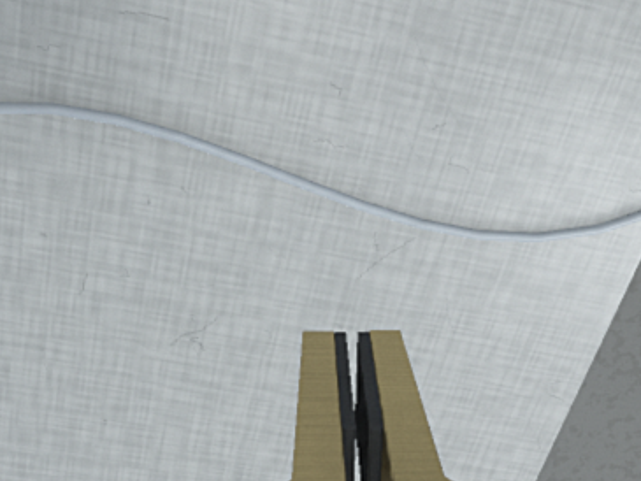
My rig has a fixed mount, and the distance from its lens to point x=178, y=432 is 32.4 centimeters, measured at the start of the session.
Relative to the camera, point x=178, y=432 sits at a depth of 32.4 centimeters.
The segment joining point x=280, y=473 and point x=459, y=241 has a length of 13 centimeters.
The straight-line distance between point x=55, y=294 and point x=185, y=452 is 8.9 centimeters.
